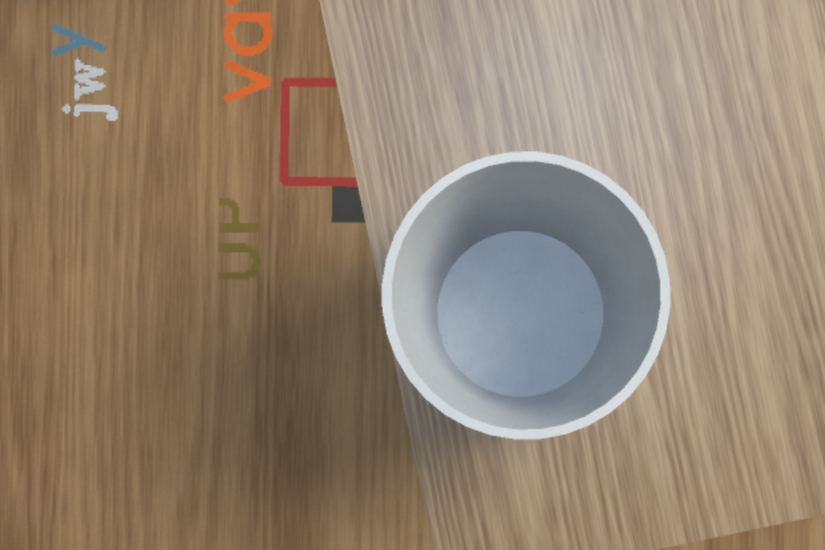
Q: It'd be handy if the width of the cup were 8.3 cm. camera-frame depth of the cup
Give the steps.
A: Real size ≈ 8.9 cm
Edges: (383, 295), (668, 295)
Size in the image = 668 − 383 = 285 px
Focal length ≈ 3280 px
Depth = focal length × real size ÷ size in the image = 3280 × 8.9 ÷ 285 = 102.4 cm
